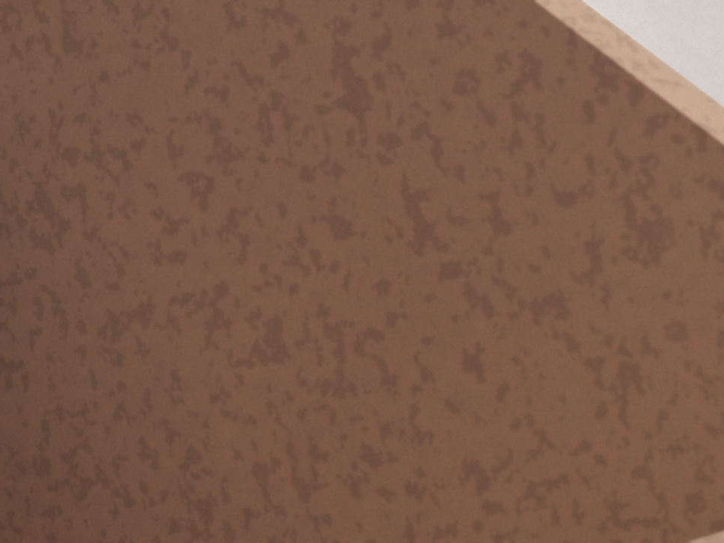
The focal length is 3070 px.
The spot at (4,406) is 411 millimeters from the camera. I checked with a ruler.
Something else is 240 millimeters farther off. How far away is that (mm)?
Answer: 651 millimeters
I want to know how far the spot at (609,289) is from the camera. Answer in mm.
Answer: approx. 335 millimeters
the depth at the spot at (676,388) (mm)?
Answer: approx. 331 millimeters
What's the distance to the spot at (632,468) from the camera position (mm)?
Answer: approx. 337 millimeters
